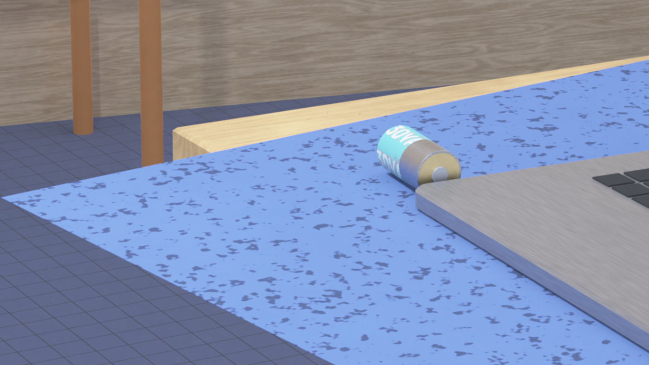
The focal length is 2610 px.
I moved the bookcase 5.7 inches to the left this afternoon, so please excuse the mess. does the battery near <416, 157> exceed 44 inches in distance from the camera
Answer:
yes
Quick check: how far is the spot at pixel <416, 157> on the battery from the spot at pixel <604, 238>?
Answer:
about 5 inches
